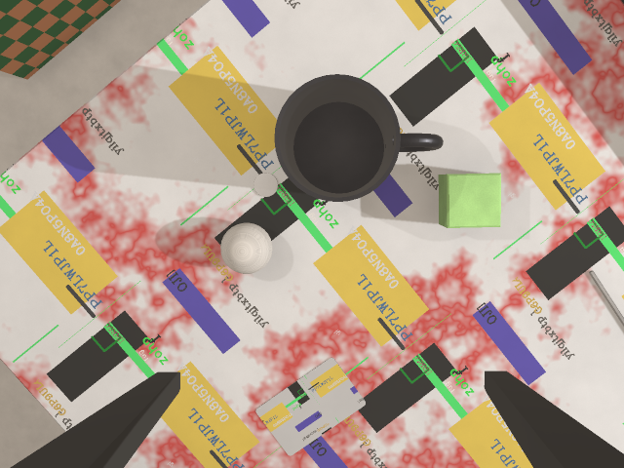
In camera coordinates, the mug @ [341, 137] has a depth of 47.5 cm.
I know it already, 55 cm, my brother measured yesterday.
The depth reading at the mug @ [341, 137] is 55 cm.
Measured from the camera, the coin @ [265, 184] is 56.1 cm away.
